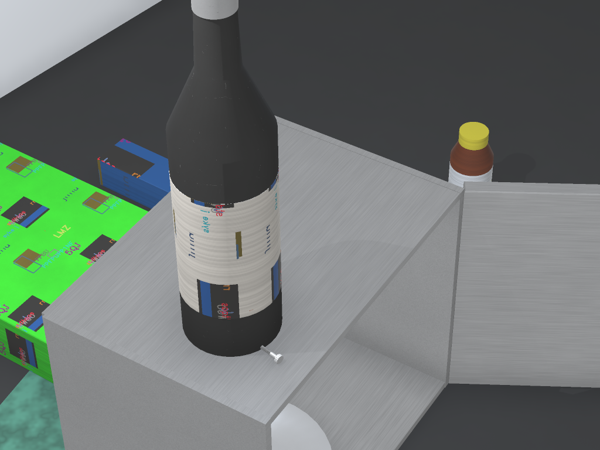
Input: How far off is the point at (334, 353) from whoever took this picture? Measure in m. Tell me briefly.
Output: Close to 1.457 m.
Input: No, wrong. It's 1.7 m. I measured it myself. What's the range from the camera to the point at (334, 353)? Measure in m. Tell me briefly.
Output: The stated value is 1.7 m.
